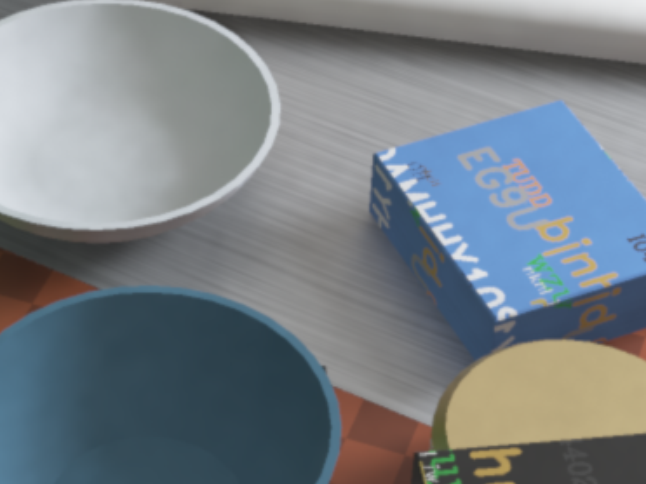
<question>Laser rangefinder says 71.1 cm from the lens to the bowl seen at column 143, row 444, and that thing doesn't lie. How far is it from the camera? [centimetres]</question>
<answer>71.1 cm.</answer>
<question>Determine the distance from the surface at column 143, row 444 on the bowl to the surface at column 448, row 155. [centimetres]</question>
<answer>15.3 cm.</answer>
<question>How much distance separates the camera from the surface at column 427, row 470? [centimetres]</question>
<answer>59.9 cm.</answer>
